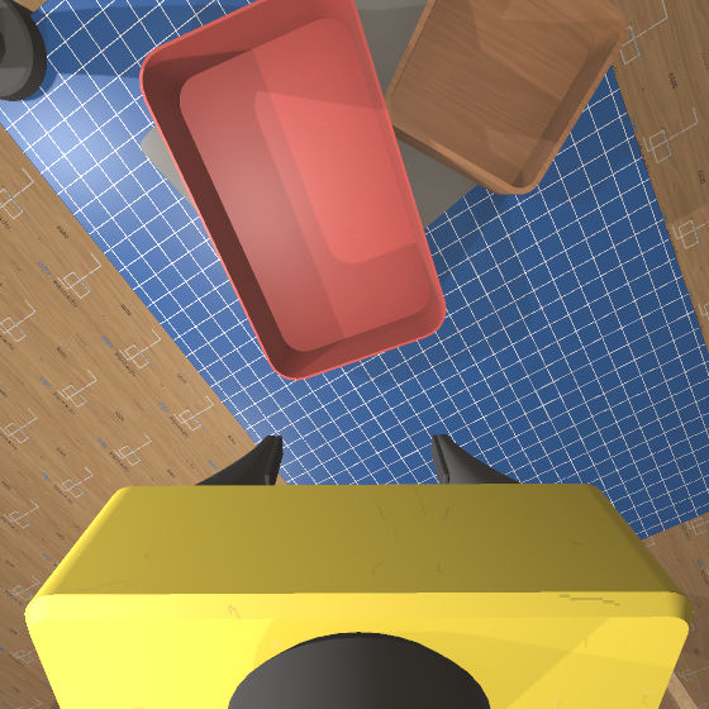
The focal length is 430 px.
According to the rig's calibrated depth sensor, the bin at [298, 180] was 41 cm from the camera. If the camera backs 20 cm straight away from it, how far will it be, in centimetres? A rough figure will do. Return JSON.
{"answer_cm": 61}
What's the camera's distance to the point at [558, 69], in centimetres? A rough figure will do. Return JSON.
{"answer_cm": 38}
